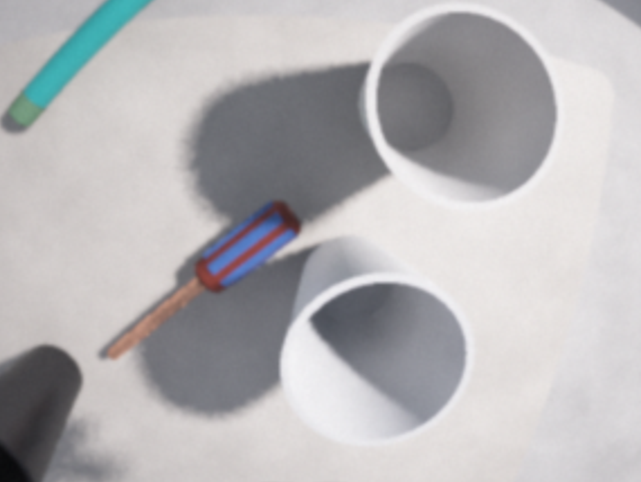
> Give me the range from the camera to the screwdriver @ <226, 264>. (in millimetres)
The distance from the camera to the screwdriver @ <226, 264> is 245 mm.
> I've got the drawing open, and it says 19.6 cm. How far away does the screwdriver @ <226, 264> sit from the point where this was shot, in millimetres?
The camera sees the screwdriver @ <226, 264> at a depth of 196 mm.
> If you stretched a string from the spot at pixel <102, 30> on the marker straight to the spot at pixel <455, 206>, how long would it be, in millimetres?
The direct distance between the spot at pixel <102, 30> on the marker and the spot at pixel <455, 206> works out to 150 mm.
